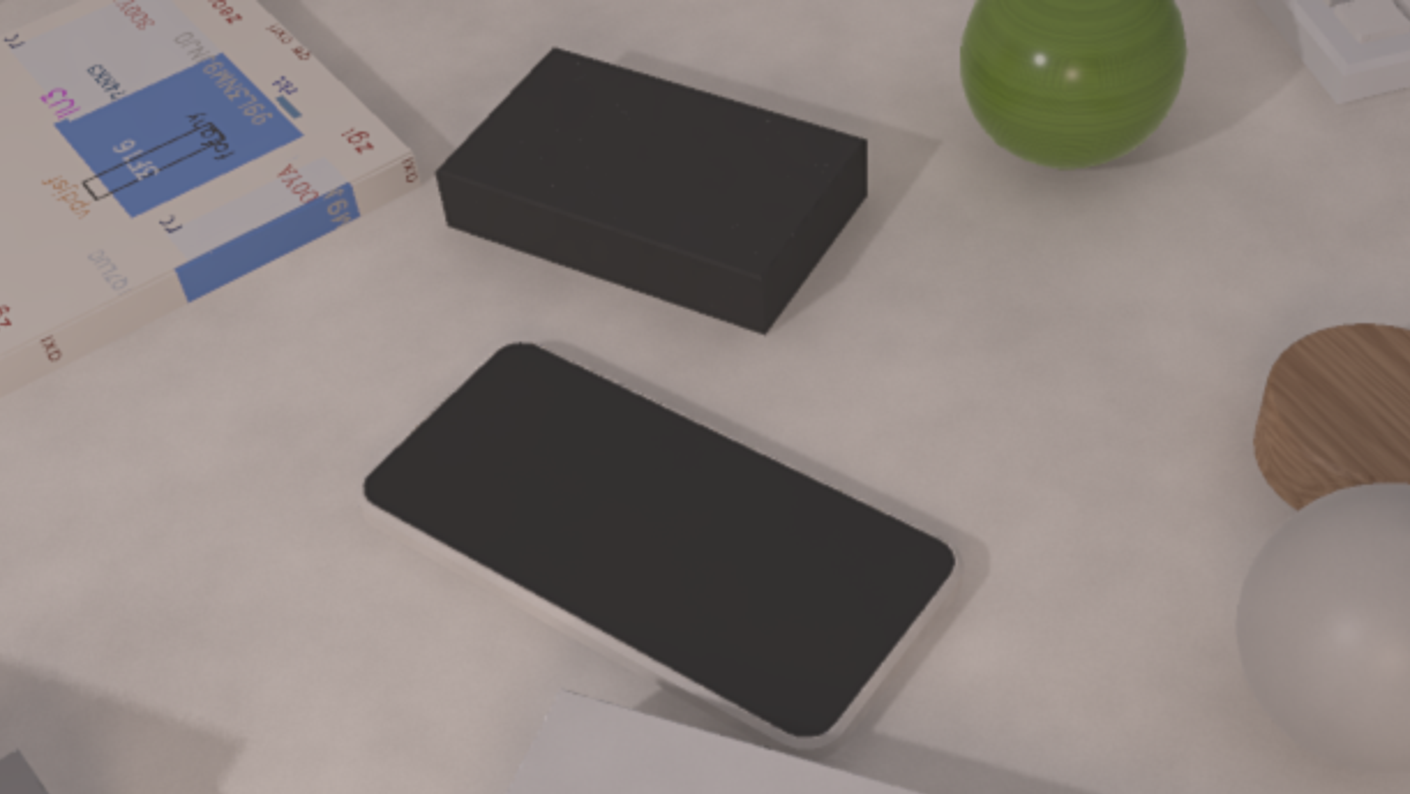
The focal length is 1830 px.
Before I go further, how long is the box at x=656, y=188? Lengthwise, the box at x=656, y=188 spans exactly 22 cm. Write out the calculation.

Real span ≈ 22.0 cm (your figure)
So the length is 22.0 cm.
